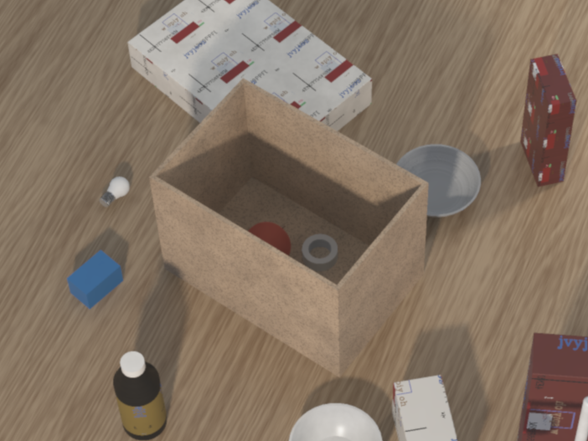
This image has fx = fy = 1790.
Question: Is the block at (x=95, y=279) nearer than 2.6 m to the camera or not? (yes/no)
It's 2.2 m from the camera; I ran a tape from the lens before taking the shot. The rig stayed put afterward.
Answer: Yes.

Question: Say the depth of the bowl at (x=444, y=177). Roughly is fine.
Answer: 2.3 m.

